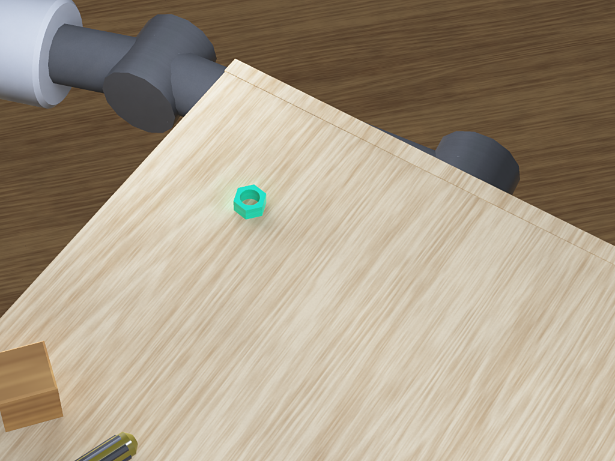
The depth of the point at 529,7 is 2891 millimeters.
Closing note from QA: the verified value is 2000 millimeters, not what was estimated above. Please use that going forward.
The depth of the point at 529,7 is 2000 millimeters.
